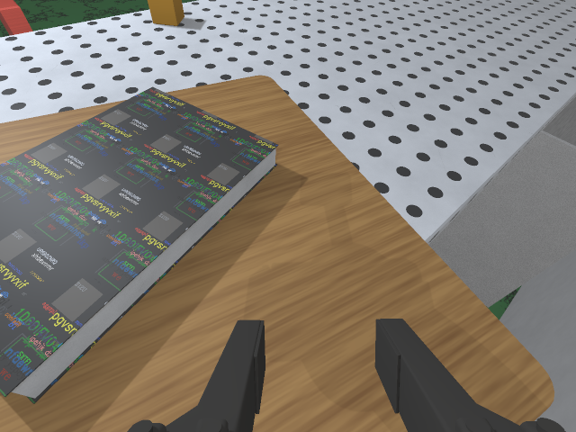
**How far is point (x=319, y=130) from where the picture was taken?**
340 millimeters, roughly.

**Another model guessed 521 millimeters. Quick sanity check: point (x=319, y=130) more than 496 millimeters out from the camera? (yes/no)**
No

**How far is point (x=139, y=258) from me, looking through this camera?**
The camera is 197 millimeters from point (x=139, y=258).

